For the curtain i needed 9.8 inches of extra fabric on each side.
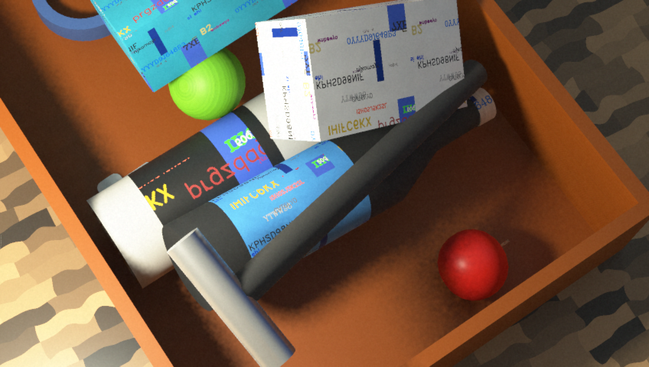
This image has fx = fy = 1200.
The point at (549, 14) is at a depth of 44.9 inches.
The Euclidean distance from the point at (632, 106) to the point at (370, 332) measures 12.8 inches.
